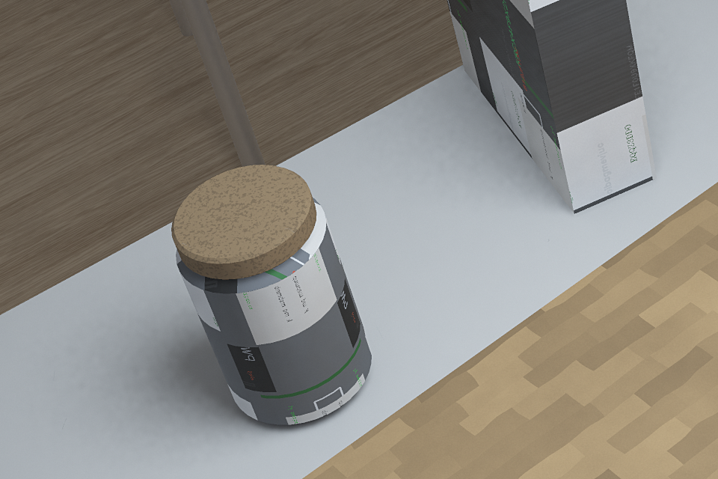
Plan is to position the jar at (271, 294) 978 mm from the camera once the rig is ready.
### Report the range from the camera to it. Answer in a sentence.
Along the camera's viewing axis, the jar at (271, 294) is 886 mm out.

